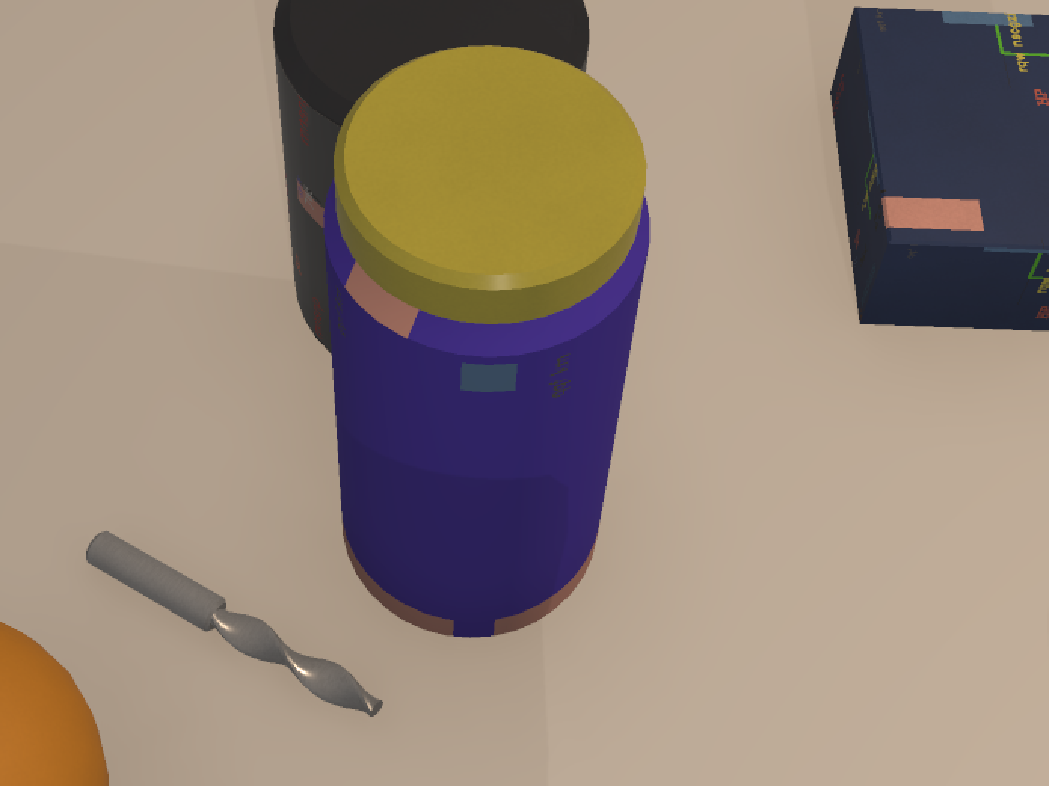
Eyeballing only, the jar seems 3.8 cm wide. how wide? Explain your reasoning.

Distance: about 36.0 cm
Endpoints: (332, 350), (632, 331)
Span in the image = sqrt((632 - 332)^2 + (350 - 331)^2) = 301 px
Focal length: about 1790 px
Physical span = distance * span in the image / focal length = 36.0 * 301 / 1790 = 6.1 cm
